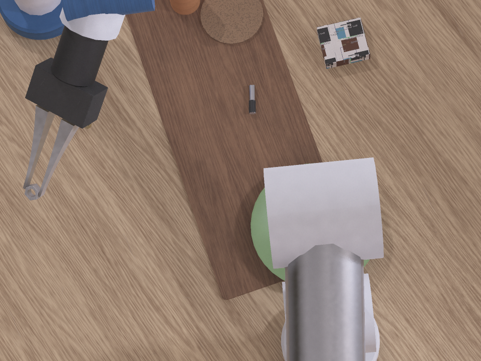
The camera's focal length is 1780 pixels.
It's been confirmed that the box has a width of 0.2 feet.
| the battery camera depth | 7.8 feet |
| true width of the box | 0.2 feet |
